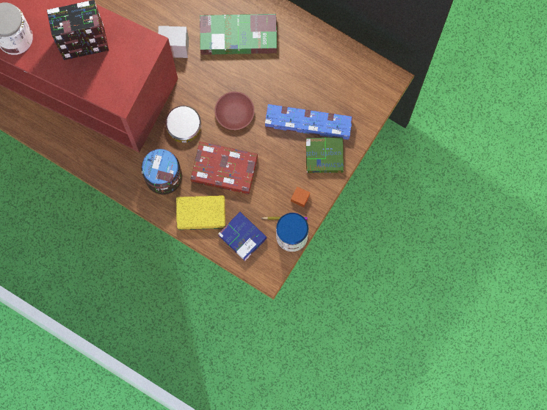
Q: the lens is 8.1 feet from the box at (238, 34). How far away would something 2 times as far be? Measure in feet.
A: Going by the figure you gave, it's 16.2 feet.
